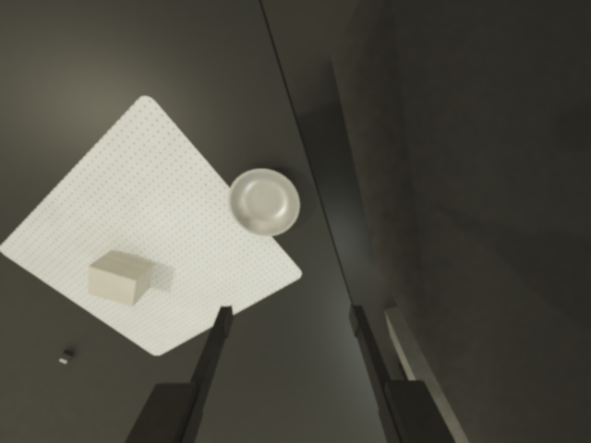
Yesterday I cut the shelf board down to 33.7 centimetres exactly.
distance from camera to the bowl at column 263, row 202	27.3 centimetres
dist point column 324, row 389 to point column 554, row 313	39.2 centimetres
